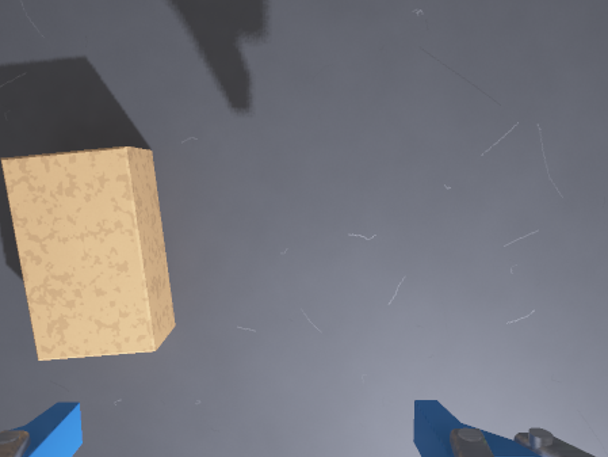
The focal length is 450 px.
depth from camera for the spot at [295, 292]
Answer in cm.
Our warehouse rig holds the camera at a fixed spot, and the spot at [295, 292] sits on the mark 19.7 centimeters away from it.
It's 19.7 centimetres.
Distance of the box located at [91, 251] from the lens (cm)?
The depth is 16.1 centimetres.
